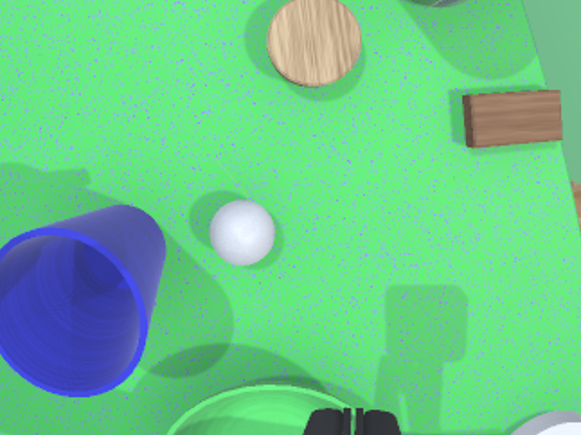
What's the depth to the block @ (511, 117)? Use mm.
282

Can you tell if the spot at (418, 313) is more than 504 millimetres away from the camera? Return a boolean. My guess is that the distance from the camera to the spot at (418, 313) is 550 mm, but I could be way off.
False.

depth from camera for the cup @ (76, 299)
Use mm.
274

